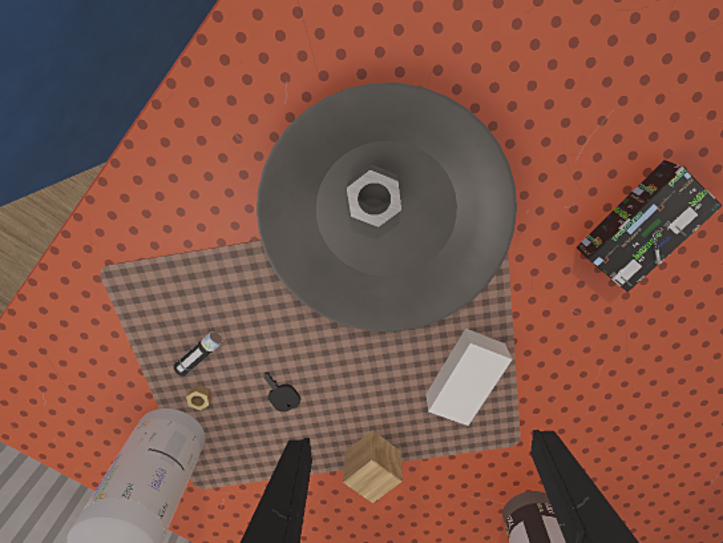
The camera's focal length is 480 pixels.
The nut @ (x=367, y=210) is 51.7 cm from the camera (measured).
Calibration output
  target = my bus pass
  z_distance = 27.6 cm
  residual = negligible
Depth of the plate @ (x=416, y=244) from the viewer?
55.2 cm.
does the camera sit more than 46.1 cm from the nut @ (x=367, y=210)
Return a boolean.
True
